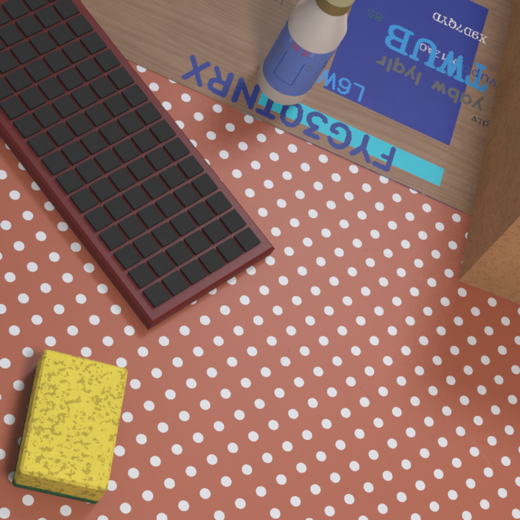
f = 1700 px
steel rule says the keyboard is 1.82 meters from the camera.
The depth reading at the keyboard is 1.82 meters.
